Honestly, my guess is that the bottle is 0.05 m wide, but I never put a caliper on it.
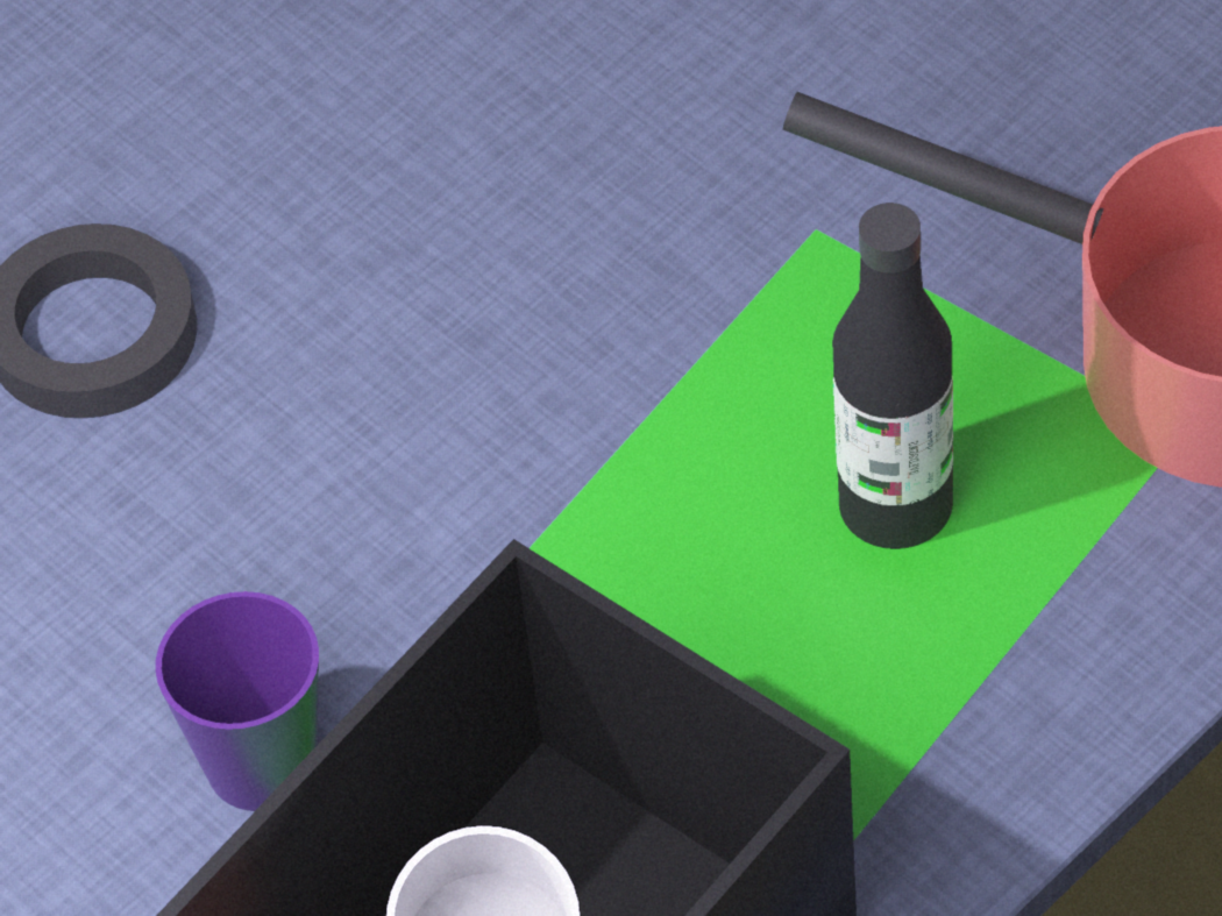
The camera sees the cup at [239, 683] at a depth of 2.29 m.
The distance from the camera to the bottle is 2.25 m.
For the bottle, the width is 0.06 m.
